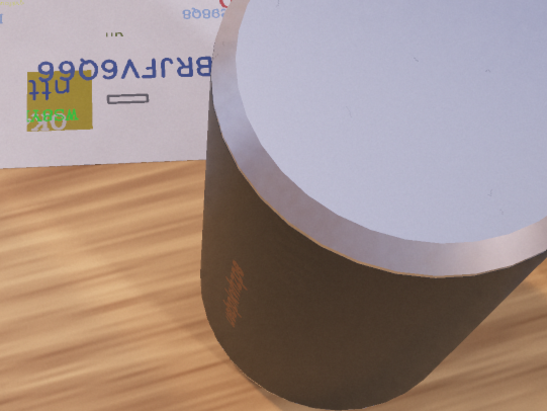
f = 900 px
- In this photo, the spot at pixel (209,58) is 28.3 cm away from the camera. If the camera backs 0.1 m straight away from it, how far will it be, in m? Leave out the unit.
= 0.383
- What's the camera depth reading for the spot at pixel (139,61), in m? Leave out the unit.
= 0.28
